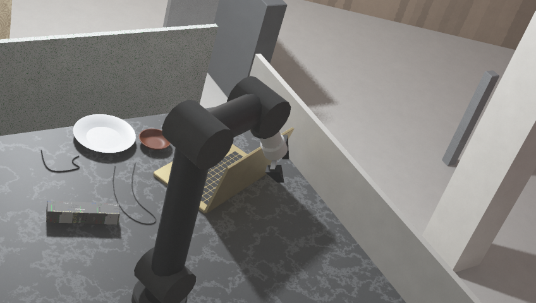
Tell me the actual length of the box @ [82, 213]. 0.6 feet
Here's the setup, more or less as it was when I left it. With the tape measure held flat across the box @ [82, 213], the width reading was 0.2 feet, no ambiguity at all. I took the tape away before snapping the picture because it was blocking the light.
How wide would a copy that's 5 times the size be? 1 foot
